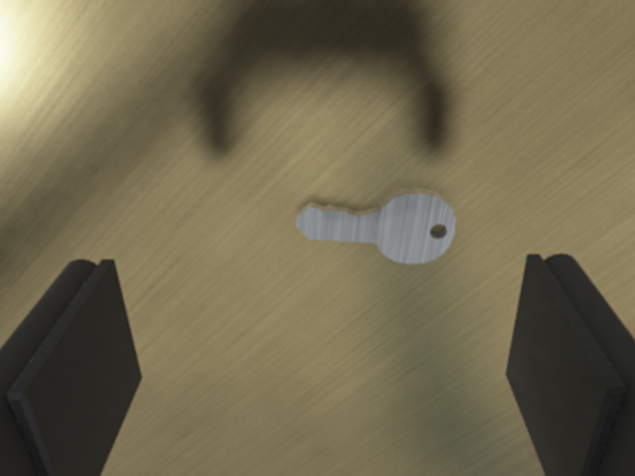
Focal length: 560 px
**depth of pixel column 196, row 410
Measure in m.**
0.164 metres, roughly.

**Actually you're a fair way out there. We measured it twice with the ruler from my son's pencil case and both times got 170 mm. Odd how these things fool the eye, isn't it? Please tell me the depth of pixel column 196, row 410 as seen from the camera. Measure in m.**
0.17 metres.

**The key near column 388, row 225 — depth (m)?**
Depth: 0.132 metres.

